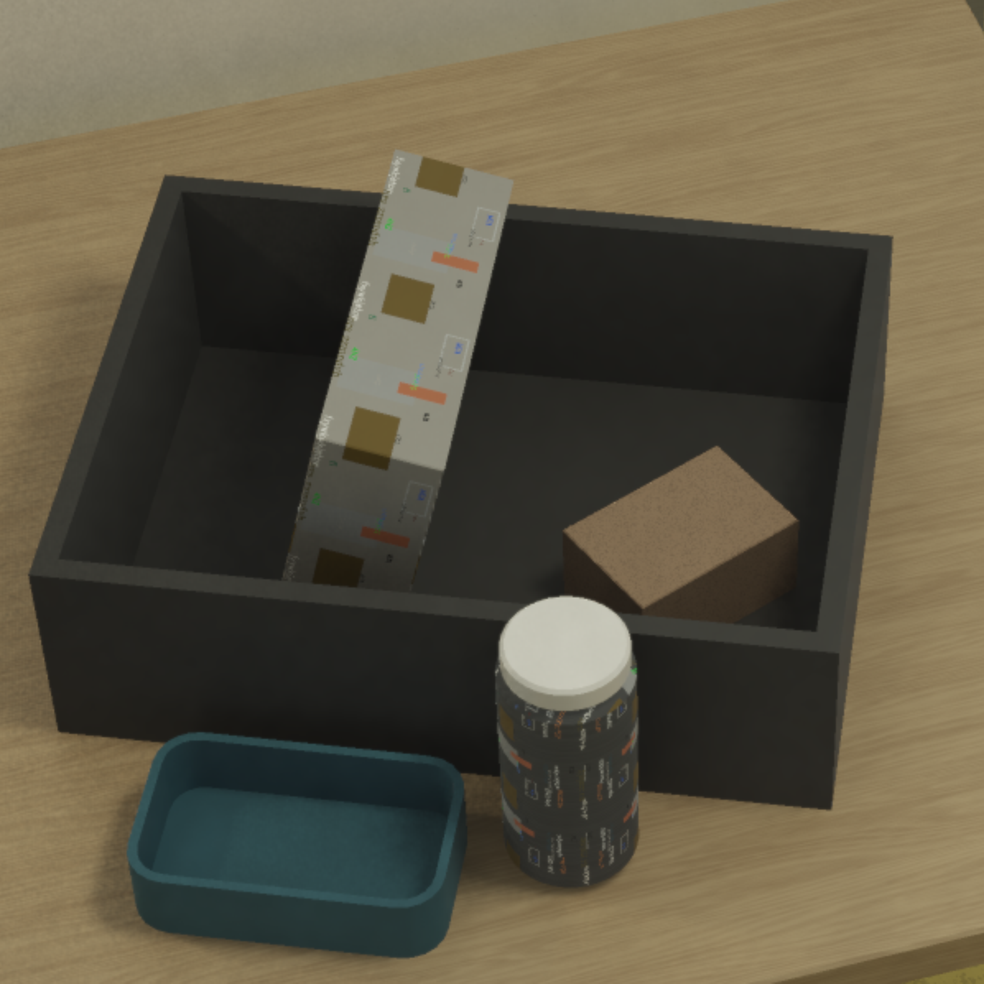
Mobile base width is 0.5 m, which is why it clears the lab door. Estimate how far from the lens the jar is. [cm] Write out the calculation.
True span: about 6.6 cm
Edge pixels: (498, 743), (637, 740)
Span in pixels = sqrt((637 - 498)^2 + (743 - 740)^2) = 139 px
Focal length: about 3630 px
Depth = focal length * true span / span in pixels = 3630 * 6.6 / 139 = 172.4 cm
